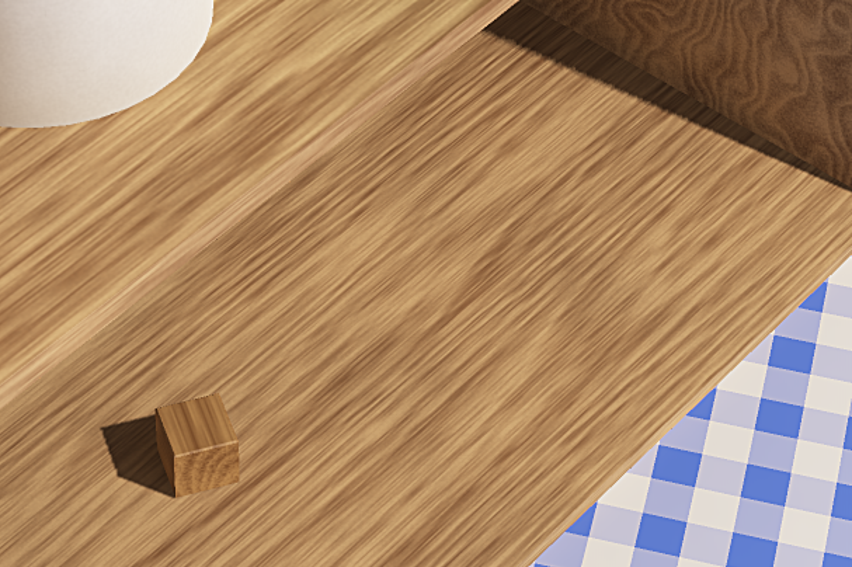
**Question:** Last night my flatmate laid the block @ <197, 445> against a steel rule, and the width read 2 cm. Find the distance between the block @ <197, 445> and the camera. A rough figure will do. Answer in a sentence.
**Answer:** That's 63 cm.

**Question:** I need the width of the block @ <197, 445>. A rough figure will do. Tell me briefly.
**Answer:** 2 cm wide.

